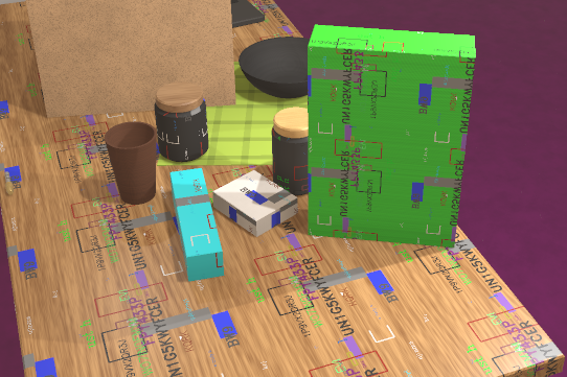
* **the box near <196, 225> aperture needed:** 4.6 centimeters
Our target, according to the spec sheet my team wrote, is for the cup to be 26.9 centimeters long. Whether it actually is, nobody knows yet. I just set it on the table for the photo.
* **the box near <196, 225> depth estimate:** 113.4 centimeters
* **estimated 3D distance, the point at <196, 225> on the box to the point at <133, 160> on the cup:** 13.3 centimeters
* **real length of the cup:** 11.3 centimeters
